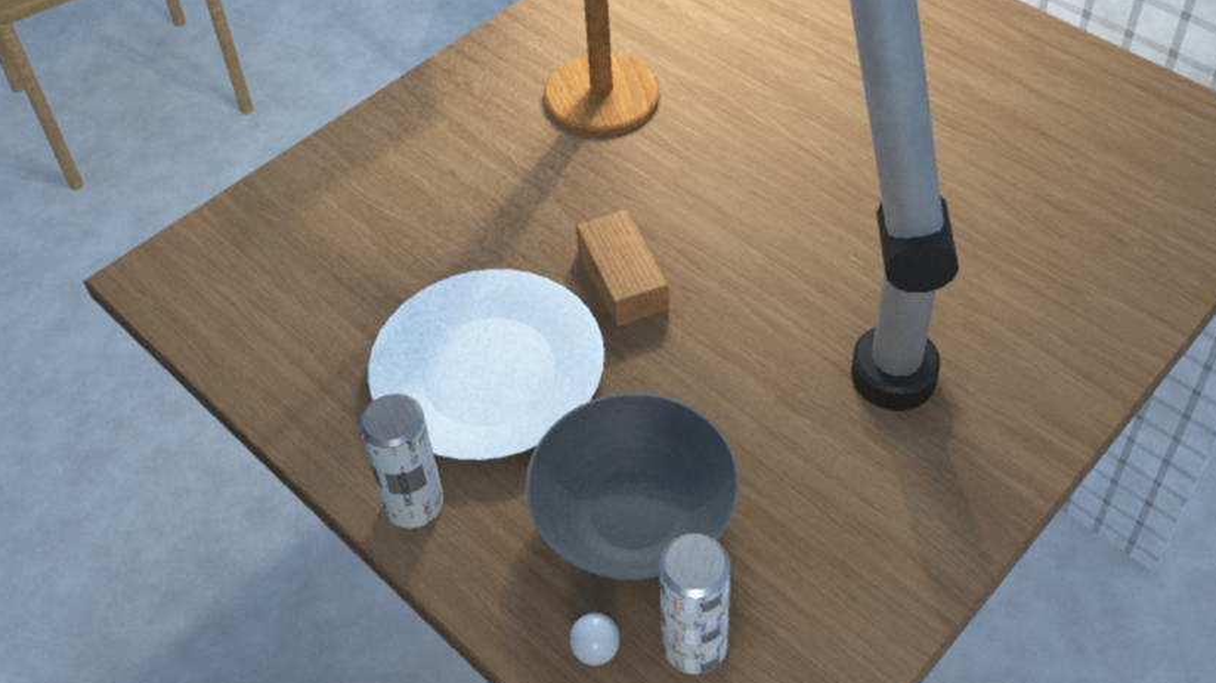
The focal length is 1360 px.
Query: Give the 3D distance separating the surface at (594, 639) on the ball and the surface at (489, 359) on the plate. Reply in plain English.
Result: ~32.4 cm
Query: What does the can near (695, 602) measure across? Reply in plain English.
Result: Somewhere near 5 cm.
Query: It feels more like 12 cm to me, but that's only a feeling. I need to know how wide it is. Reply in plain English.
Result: roughly 5 cm
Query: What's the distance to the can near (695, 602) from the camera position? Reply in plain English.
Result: 100.9 cm.
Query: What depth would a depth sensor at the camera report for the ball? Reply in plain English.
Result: Roughly 108 cm.
